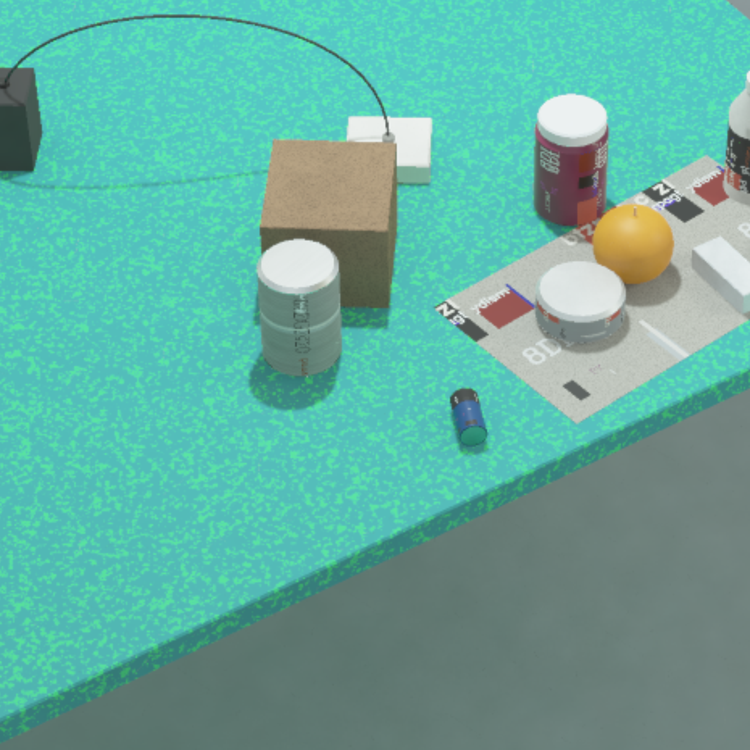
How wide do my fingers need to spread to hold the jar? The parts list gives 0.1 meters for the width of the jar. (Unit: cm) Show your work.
Actual span ≈ 10.0 cm, as given
No estimate is needed, so the answer is 10.0 cm.
